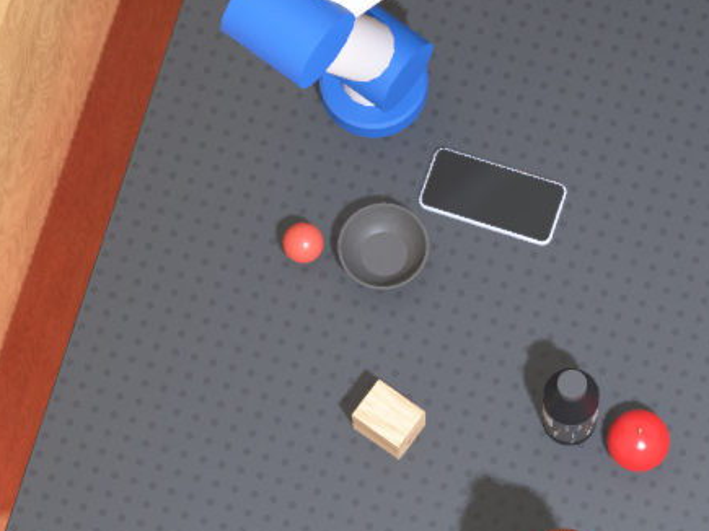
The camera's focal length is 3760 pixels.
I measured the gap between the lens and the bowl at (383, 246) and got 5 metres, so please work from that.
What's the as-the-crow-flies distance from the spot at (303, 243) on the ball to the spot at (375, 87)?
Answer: 0.23 metres
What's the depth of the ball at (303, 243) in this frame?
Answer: 4.96 metres
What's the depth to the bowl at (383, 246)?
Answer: 5 metres
